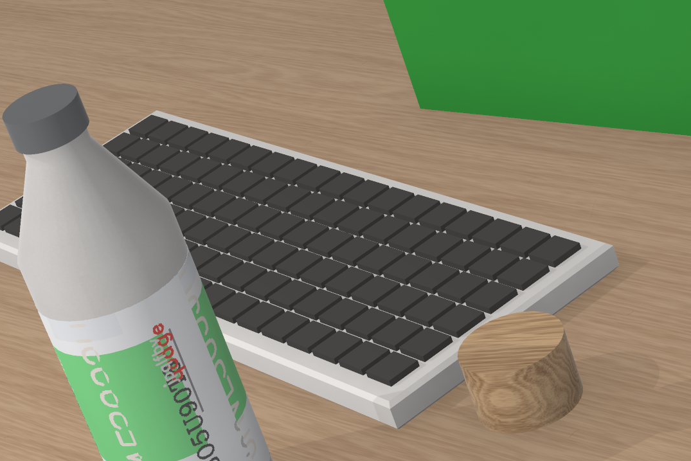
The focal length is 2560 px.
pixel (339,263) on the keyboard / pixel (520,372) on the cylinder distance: 168 millimeters
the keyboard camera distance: 1148 millimeters
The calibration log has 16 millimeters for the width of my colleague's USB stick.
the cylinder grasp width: 43 millimeters
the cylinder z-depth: 999 millimeters
